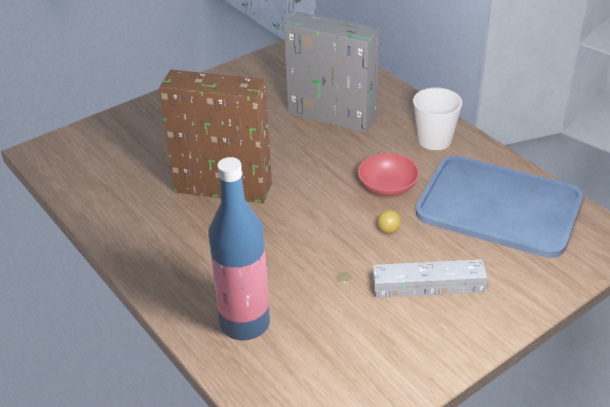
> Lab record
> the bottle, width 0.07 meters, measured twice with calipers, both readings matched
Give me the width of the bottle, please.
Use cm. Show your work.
Actual size: about 7.0 cm (given)
No estimate is needed, so the answer is 7.0 cm.
